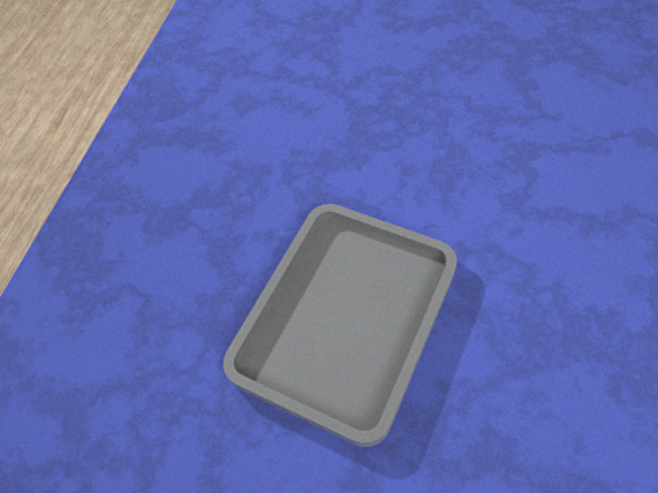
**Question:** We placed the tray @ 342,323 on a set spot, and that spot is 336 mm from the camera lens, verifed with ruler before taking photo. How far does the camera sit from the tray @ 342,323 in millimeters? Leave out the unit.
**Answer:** 336

